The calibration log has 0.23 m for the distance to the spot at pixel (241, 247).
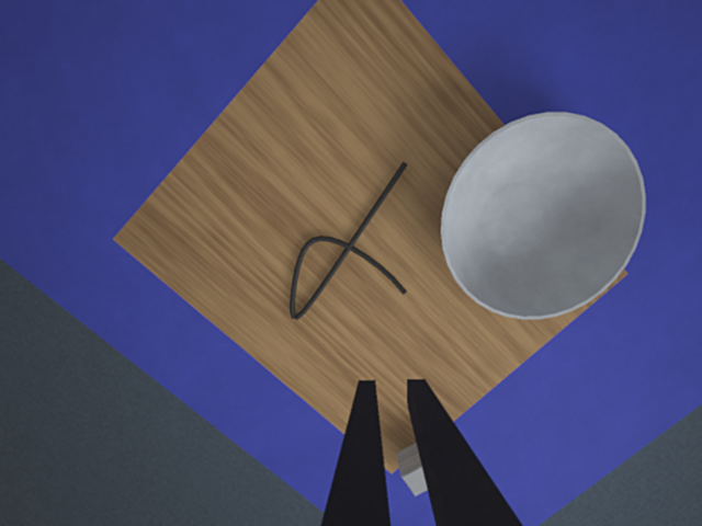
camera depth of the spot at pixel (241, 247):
0.23 m.
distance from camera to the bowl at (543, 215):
0.228 m.
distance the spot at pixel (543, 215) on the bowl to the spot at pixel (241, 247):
0.226 m.
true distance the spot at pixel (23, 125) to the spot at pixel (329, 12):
0.221 m.
